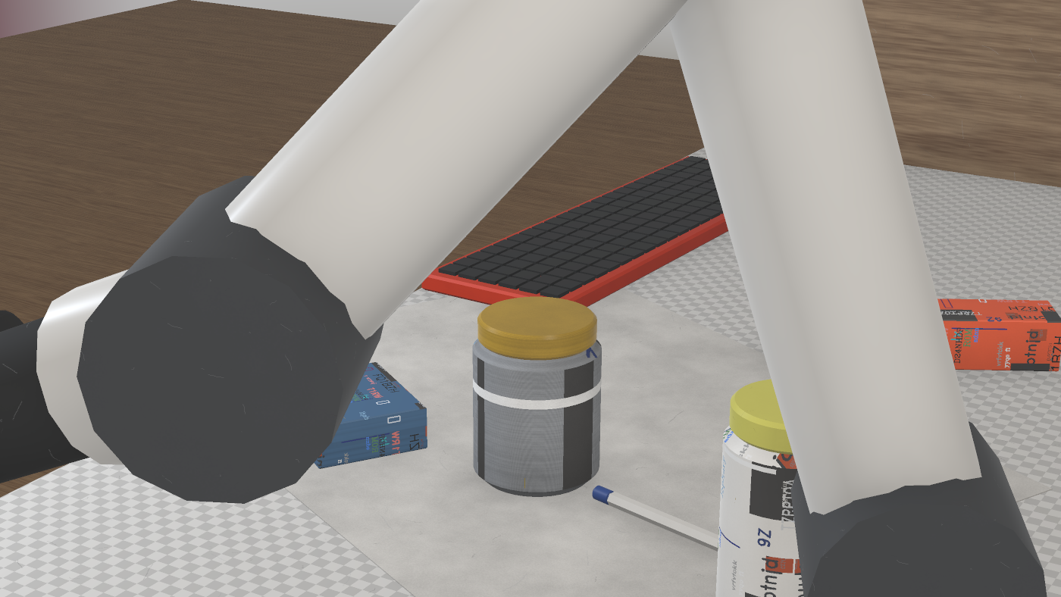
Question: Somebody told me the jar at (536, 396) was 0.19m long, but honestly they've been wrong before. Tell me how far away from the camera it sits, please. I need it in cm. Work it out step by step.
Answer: Real size: about 11.8 cm
Endpoints: (537, 297), (537, 496)
Apparent size = 496 - 297 = 199 px
Focal length: about 1720 px
Distance = focal length * real size / apparent size = 1720 * 11.8 / 199 = 102.0 cm
